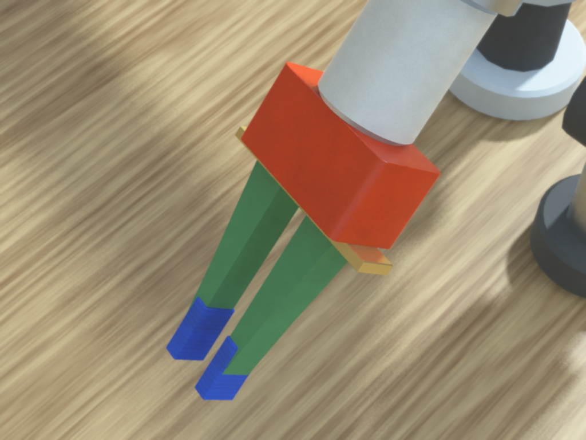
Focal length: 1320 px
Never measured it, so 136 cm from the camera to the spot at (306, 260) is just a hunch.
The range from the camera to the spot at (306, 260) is 57 cm.
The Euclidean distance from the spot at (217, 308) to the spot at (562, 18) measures 54 cm.
